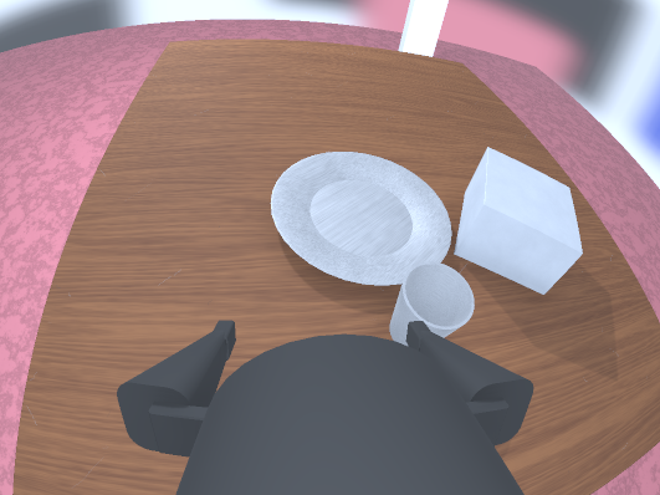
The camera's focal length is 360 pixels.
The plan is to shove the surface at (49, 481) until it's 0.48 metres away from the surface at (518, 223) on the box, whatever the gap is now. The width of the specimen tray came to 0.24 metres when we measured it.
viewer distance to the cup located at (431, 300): 0.38 metres
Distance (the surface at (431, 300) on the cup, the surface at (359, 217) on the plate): 0.16 metres
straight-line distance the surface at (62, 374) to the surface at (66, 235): 1.53 metres
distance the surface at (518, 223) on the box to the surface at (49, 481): 0.58 metres
